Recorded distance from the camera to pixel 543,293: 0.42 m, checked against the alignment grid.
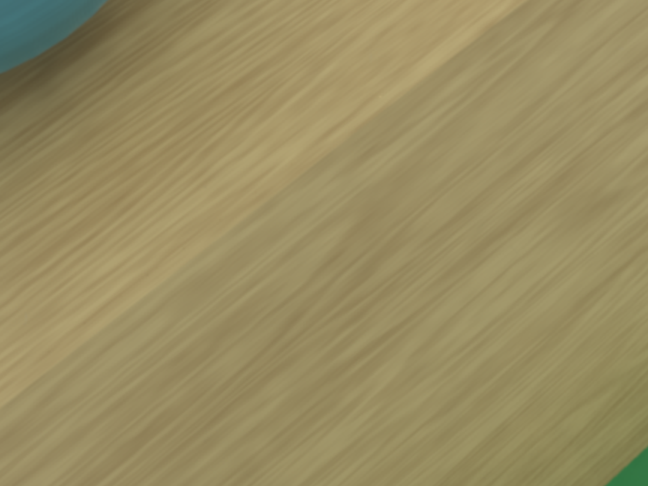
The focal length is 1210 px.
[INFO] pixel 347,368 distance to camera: 0.366 m
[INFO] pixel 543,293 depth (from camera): 0.42 m
